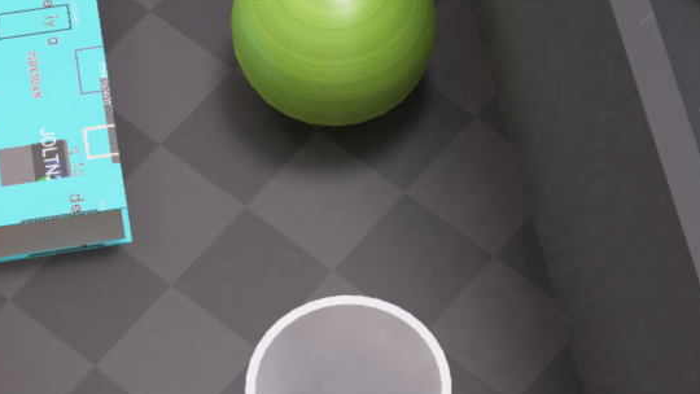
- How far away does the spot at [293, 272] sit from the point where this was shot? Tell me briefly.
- About 1051 mm.
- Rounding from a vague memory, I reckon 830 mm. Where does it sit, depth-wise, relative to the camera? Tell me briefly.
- Somewhere near 1051 mm.
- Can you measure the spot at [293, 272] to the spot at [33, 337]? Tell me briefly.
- roughly 95 mm
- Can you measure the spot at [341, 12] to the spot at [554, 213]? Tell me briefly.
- 102 mm or so.
